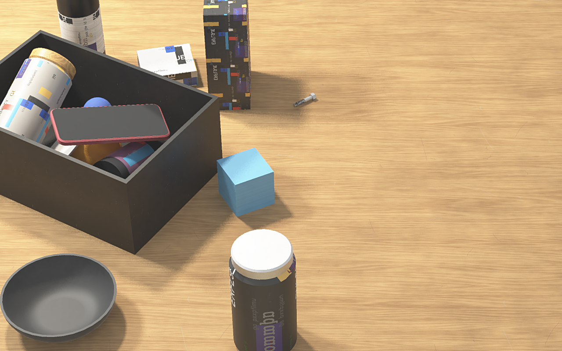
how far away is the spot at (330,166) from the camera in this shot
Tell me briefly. 187 cm from the camera.
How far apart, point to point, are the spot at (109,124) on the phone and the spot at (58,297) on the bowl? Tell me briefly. roughly 24 cm
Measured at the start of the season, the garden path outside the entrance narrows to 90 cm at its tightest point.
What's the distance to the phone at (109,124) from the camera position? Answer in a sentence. It's 178 cm away.
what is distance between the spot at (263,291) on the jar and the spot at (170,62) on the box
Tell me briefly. 58 cm or so.
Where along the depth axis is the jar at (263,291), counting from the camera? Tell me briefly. 153 cm from the camera.
